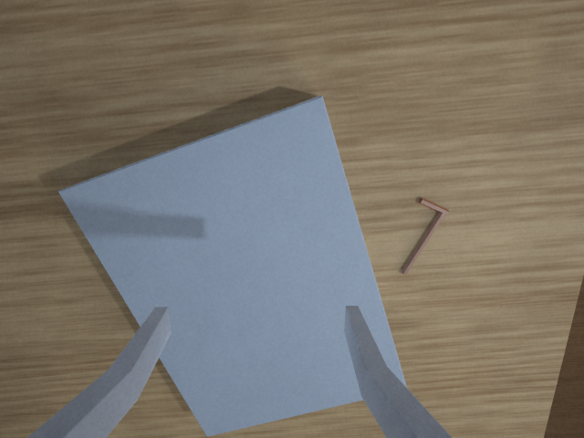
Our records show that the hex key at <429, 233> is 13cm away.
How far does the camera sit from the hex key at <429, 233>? 13cm
